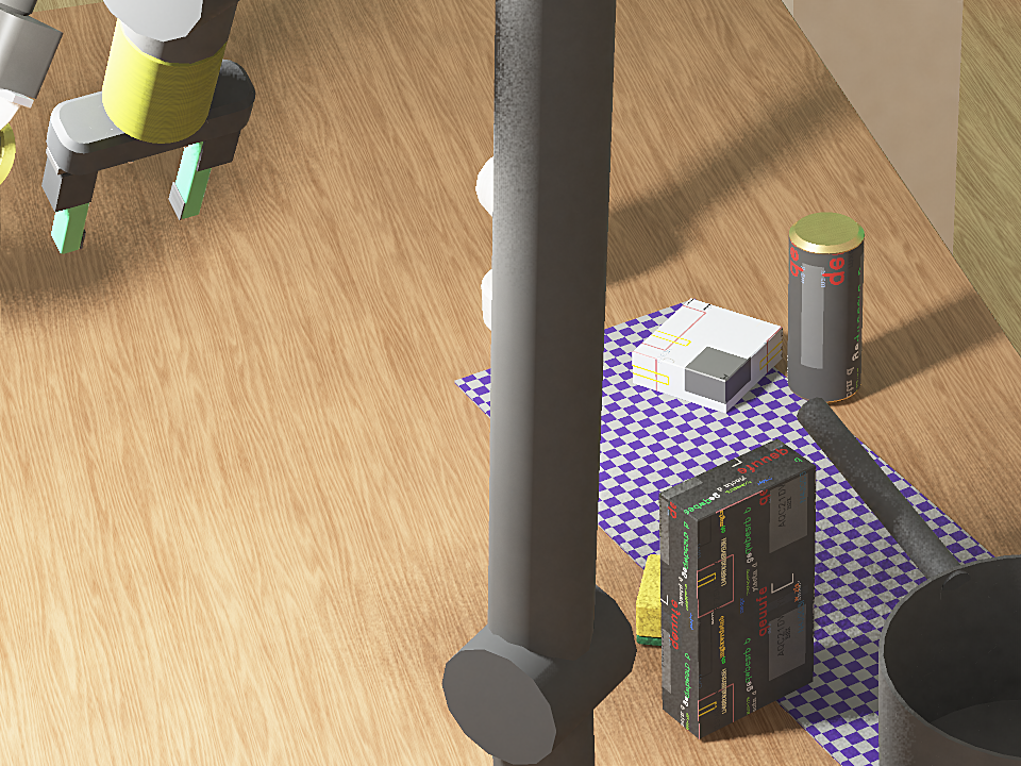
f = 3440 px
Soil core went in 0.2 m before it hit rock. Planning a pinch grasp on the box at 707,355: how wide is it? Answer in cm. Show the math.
Depth: about 250.2 cm
Edge pixels: (649, 337), (765, 373)
Size in the image = sqrt((765 - 649)^2 + (373 - 337)^2) = 121 px
True size = depth * size in the image / focal length = 250.2 * 121 / 3440 = 8.8 cm
